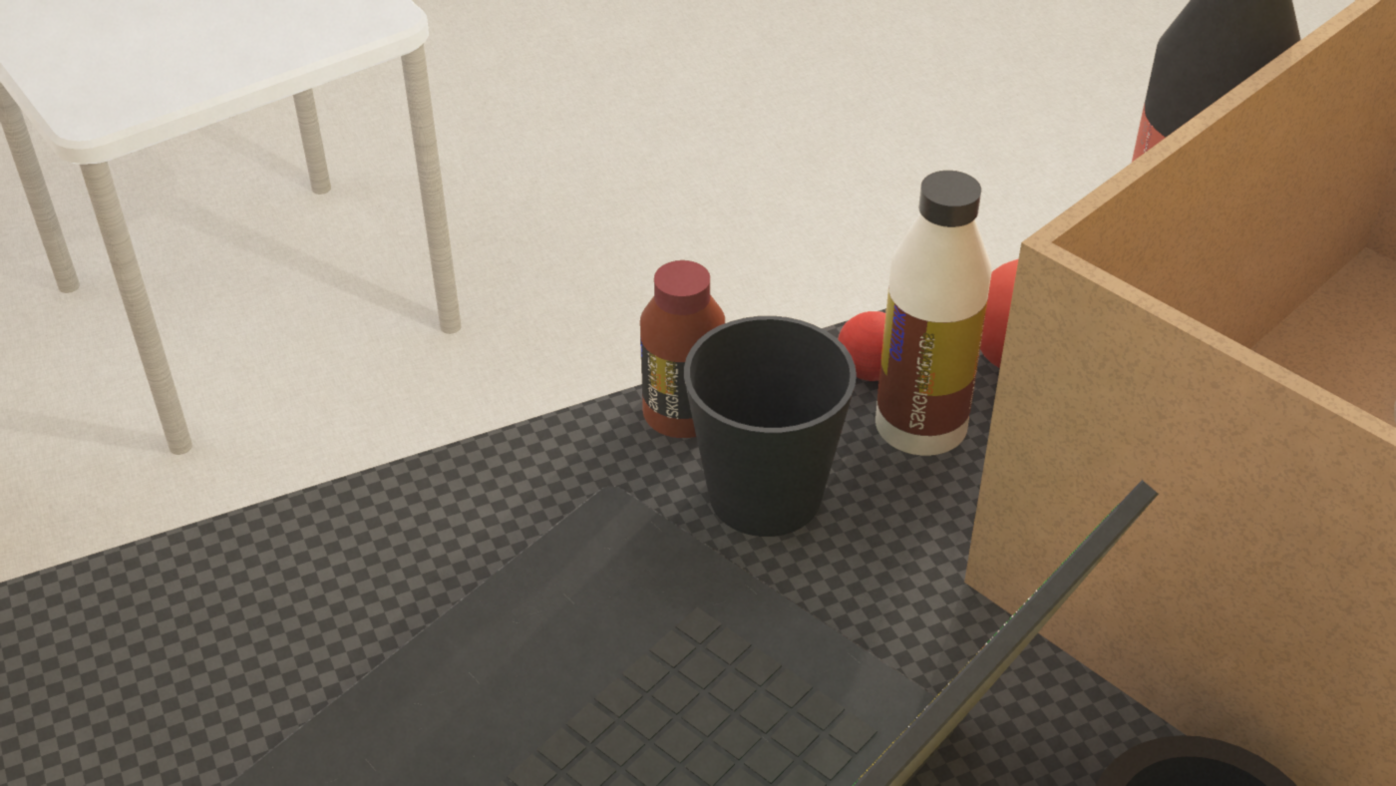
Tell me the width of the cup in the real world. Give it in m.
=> 0.077 meters
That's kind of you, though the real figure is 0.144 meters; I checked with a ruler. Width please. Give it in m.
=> 0.144 meters
